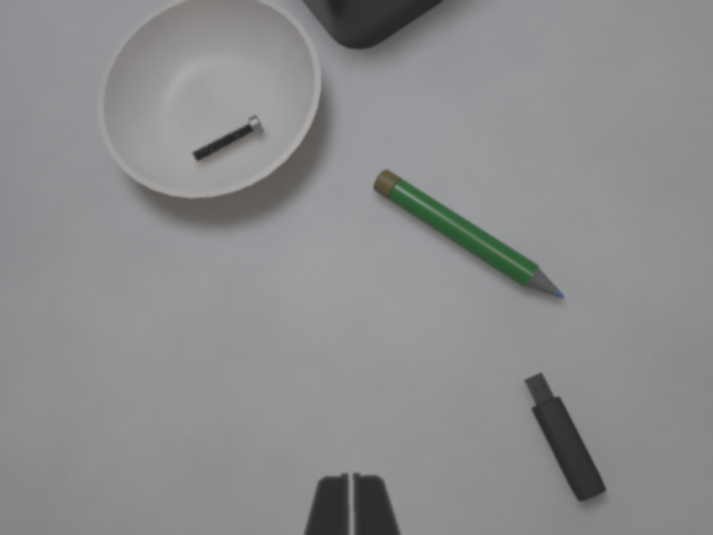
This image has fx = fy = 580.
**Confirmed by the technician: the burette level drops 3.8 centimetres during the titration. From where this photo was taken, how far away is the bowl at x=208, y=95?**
31.1 centimetres

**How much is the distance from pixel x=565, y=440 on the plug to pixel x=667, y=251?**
10.1 centimetres

